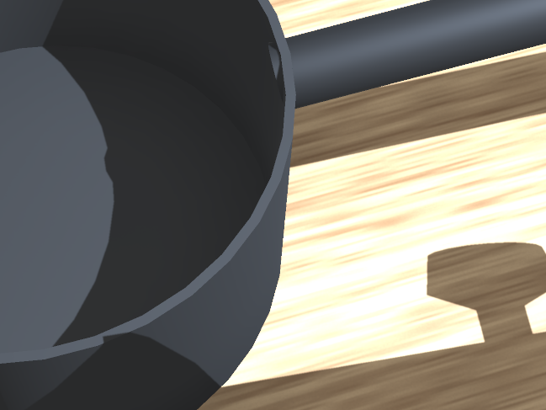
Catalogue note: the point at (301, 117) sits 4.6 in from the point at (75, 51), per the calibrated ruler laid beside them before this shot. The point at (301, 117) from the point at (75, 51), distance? I'll go with the given 4.6 in.
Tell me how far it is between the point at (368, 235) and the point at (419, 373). I get 2.9 in.
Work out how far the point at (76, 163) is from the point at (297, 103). Straight line: 5.9 in.
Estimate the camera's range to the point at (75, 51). The depth is 30 in.
